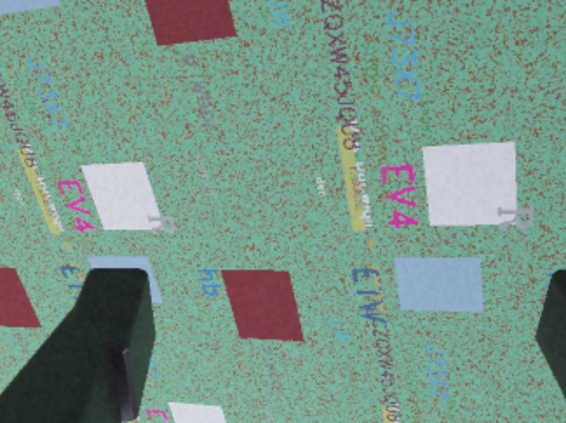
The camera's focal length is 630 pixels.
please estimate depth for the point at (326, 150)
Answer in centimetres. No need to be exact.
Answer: 35
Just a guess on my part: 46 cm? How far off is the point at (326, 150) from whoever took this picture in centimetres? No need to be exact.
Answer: 35
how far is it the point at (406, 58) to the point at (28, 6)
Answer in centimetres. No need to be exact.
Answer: 21
